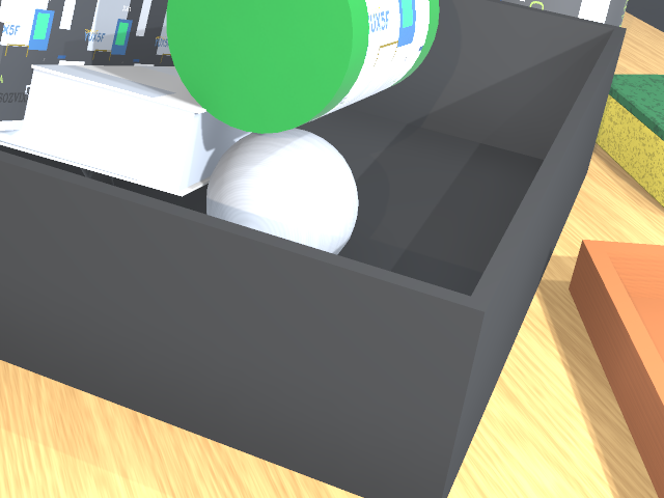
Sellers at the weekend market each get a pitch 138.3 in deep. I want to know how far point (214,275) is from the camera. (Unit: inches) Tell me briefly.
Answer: Somewhere near 10.6 in.
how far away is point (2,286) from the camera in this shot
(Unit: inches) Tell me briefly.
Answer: Roughly 12 in.
